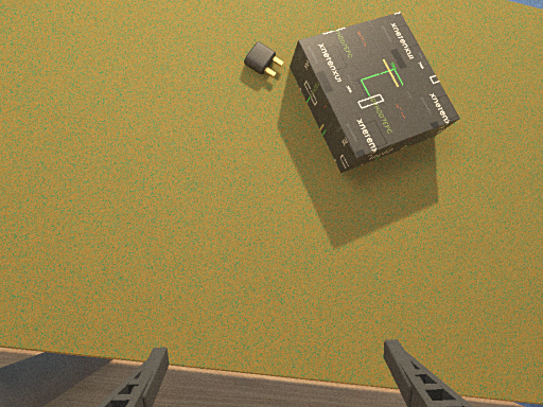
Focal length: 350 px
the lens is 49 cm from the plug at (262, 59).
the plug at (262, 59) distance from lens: 49 cm
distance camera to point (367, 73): 46.4 cm
